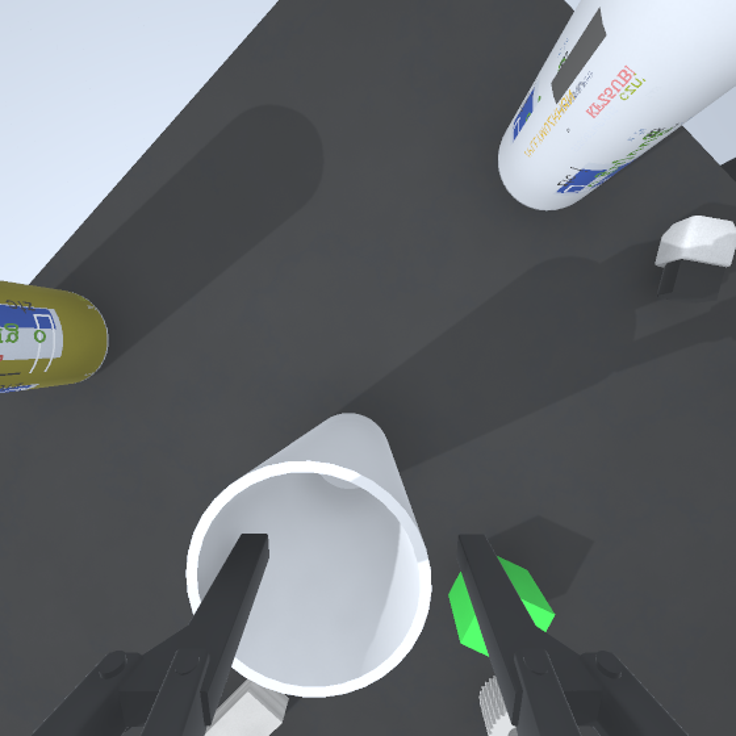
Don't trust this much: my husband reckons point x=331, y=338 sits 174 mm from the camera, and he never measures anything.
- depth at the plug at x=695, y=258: 169 mm
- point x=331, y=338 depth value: 200 mm
